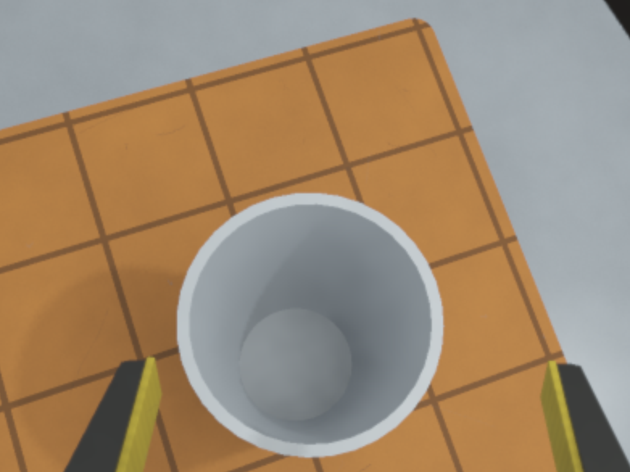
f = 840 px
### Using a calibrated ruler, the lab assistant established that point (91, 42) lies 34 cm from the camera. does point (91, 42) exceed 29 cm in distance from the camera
Yes

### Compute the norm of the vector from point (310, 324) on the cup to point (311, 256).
6 cm

